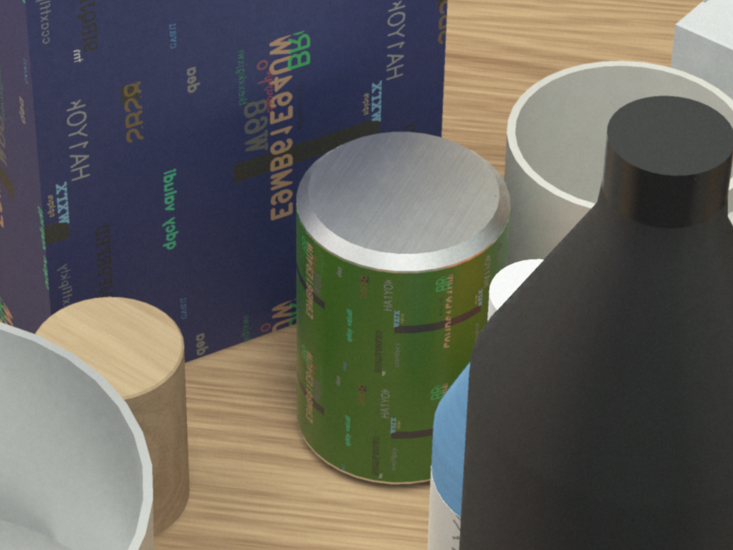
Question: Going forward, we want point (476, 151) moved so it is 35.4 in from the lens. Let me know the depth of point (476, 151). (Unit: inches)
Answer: 44 in

